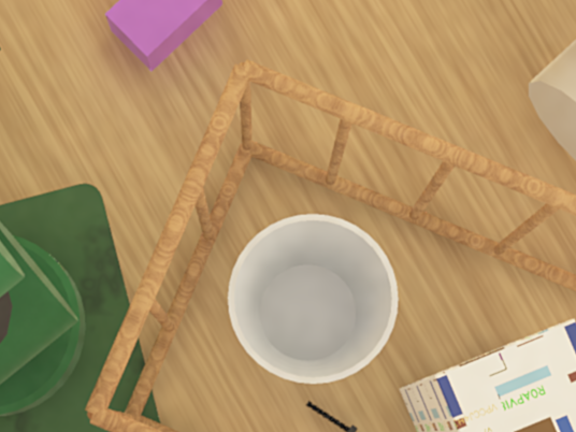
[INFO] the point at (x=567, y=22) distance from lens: 36.2 inches
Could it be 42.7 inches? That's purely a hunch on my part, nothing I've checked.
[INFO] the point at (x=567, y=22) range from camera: 36.2 inches
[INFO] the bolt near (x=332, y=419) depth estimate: 34.5 inches
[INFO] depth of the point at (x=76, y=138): 35.6 inches
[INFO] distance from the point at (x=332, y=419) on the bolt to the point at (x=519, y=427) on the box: 7.6 inches
